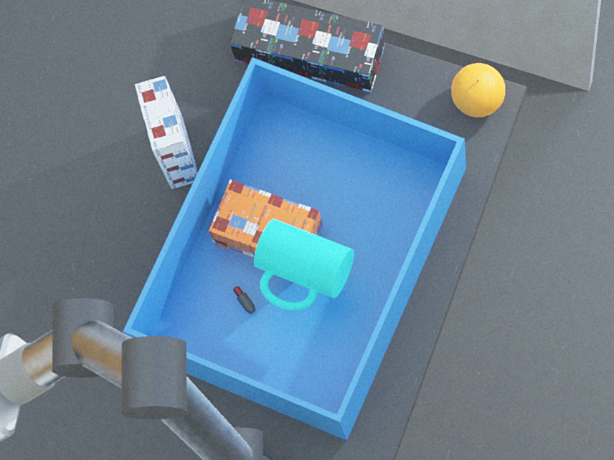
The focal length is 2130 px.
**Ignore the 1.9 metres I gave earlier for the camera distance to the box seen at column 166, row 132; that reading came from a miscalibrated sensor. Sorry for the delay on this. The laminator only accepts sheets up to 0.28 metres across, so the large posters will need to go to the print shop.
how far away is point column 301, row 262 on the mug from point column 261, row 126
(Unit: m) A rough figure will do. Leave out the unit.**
0.3

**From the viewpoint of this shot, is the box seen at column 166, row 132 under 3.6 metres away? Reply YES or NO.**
YES

